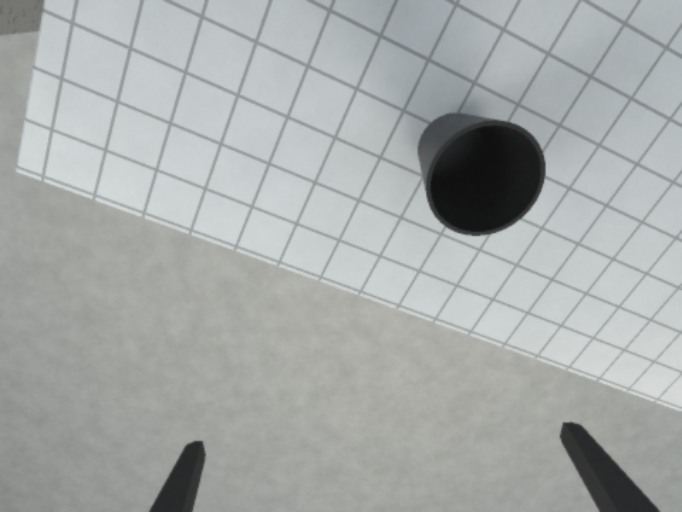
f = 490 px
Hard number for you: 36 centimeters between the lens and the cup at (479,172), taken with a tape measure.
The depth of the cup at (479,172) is 36 centimeters.
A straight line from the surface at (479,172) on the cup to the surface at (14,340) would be 145 centimeters long.
